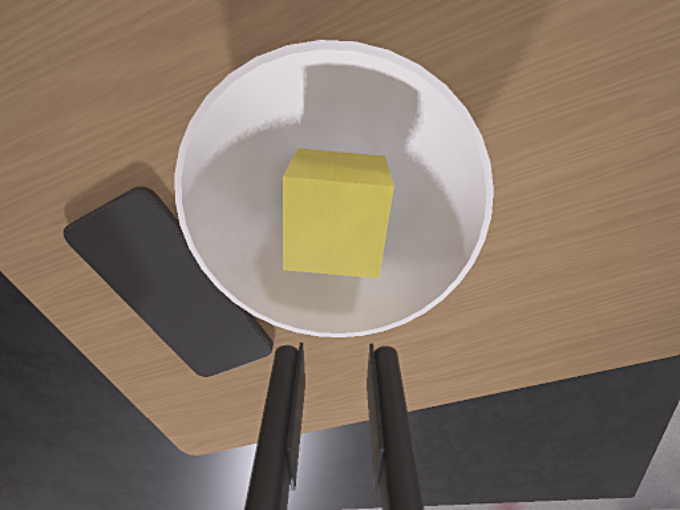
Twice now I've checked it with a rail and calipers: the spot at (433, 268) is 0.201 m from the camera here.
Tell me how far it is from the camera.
0.201 m
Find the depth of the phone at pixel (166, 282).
0.248 m
